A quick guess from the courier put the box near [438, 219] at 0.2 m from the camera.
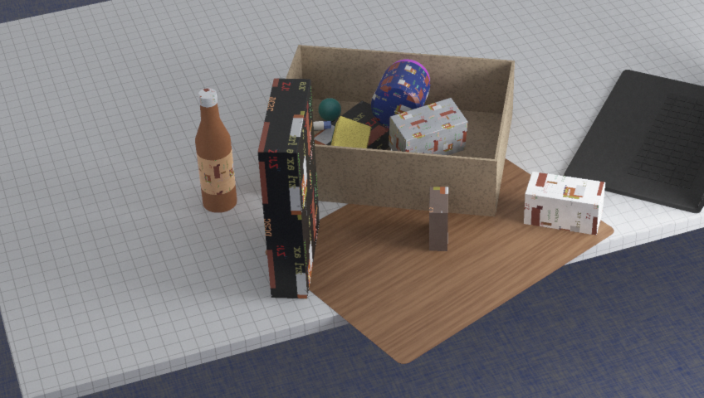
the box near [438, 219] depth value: 2.5 m
